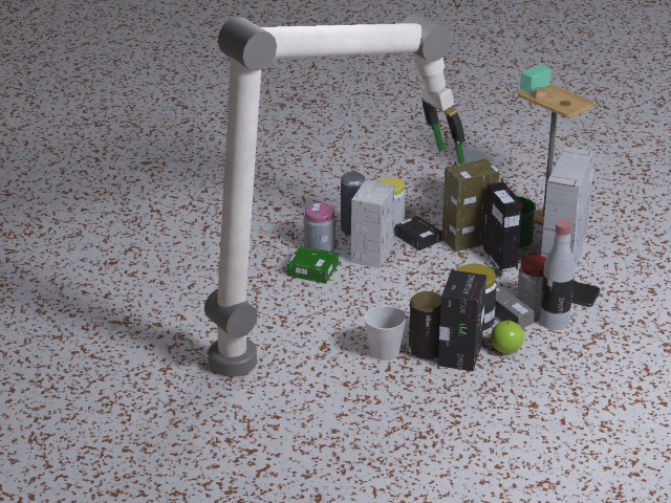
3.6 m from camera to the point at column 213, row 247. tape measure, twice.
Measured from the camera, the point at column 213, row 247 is 3.6 m away.
